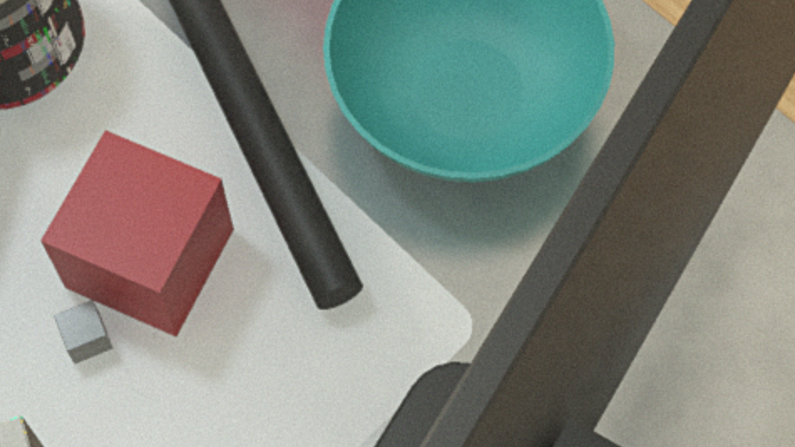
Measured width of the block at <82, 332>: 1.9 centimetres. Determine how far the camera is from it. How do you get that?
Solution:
True size = 1.9 cm (given)
Opposite edges: (64, 339), (103, 324)
Size in pixels = sqrt((103 - 64)**2 + (339 - 324)**2) = 42 px
Focal length ~ 1700 px
Depth = focal length * true size / size in pixels = 1700 * 1.9 / 42 = 76.9 cm
